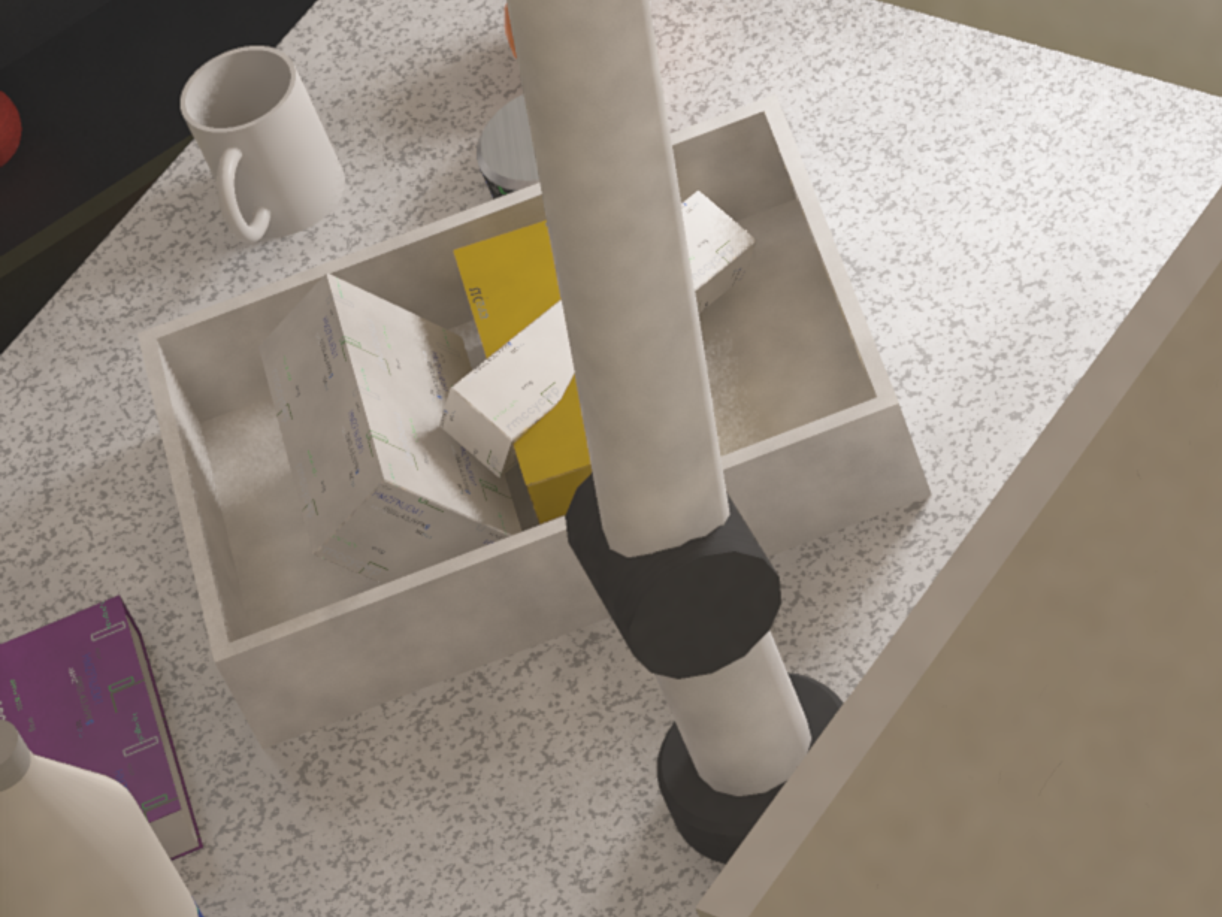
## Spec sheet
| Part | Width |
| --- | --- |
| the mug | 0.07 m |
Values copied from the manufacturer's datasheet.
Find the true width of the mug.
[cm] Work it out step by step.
Actual size ≈ 7.0 cm (as stated)
Answer: 7.0 cm
